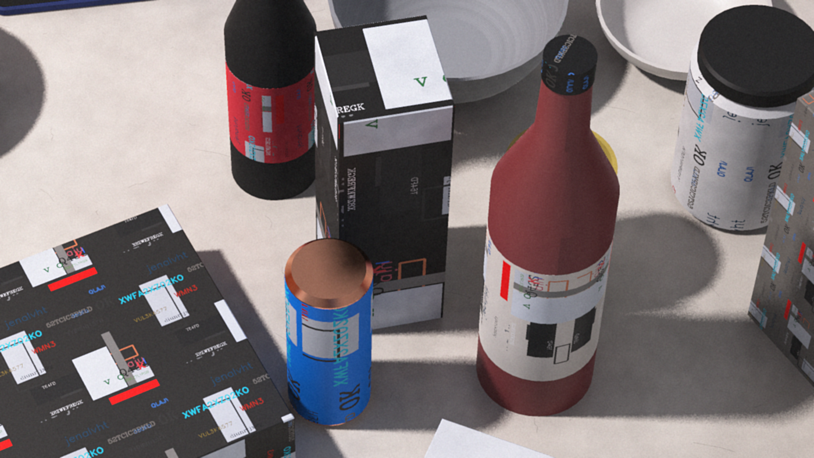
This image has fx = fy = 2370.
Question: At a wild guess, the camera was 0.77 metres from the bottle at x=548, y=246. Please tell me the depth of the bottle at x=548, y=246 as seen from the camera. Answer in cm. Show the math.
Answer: True span ≈ 7.5 cm
Endpoints: (487, 220), (614, 230)
Span in pixels = √((614 − 487)² + (230 − 220)²) = 127 px
Distance = focal length × true span ÷ span in pixels = 2370 × 7.5 ÷ 127 = 140.0 cm
